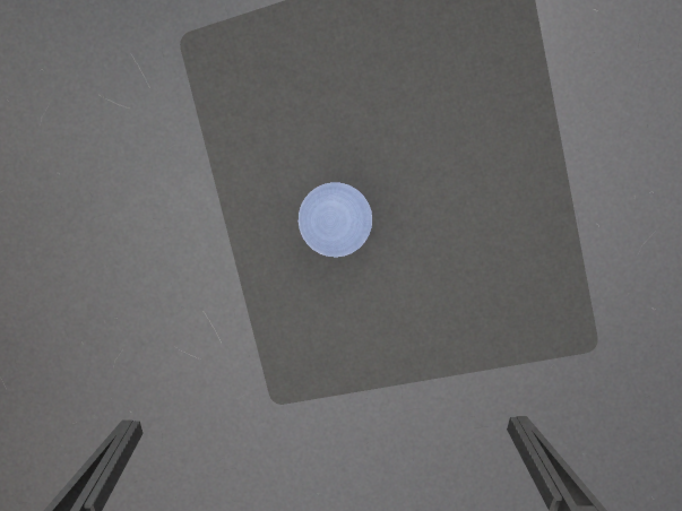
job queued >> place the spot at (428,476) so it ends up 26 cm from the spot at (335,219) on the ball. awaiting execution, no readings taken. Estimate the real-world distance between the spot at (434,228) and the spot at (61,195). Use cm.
Measured in 3D, the distance from the spot at (434,228) to the spot at (61,195) is 33.8 cm.

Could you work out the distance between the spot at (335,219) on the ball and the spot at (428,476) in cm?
Taking depth into account, the spot at (335,219) on the ball and the spot at (428,476) are 24.6 cm apart.

